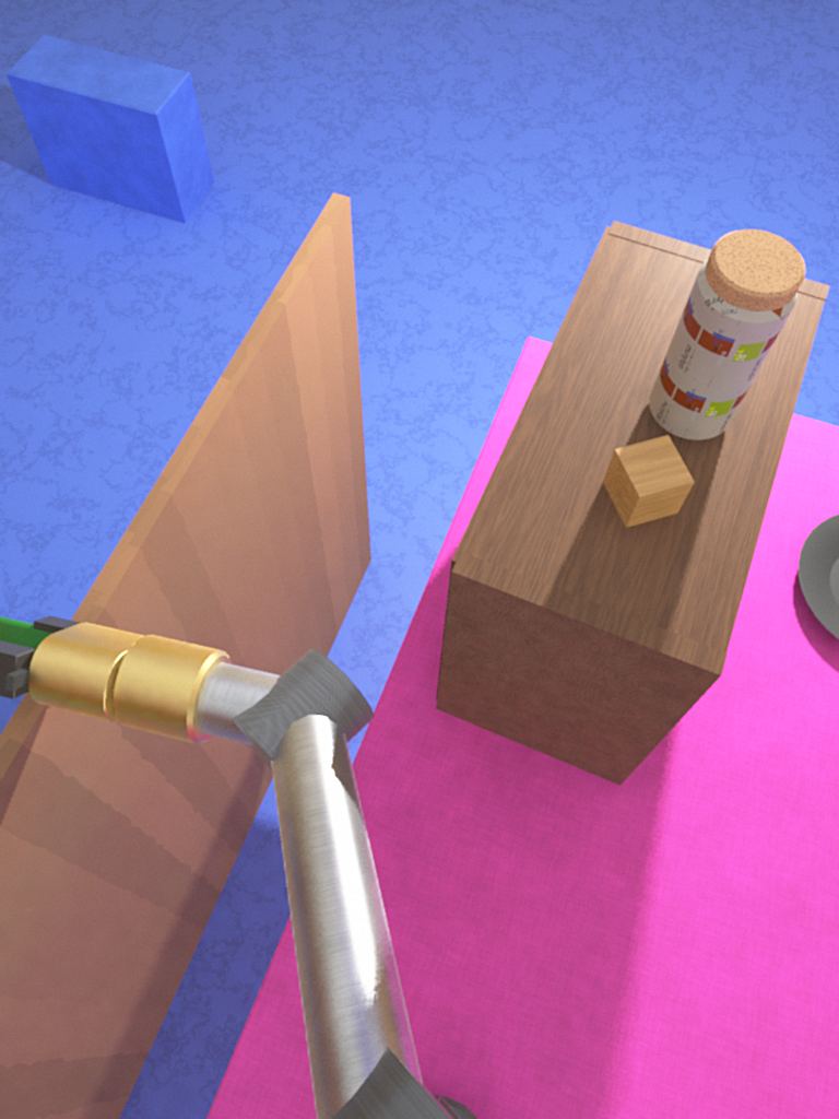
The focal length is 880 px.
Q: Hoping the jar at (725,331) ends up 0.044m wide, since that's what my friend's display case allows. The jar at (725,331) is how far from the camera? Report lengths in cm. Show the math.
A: Actual size ≈ 5.8 cm
Endpoints: (683, 313), (766, 355)
Size in the image = √((766 − 683)² + (355 − 313)²) = 93 px
Depth = focal length × actual size / size in the image = 880 × 5.8 / 93 = 54.9 cm
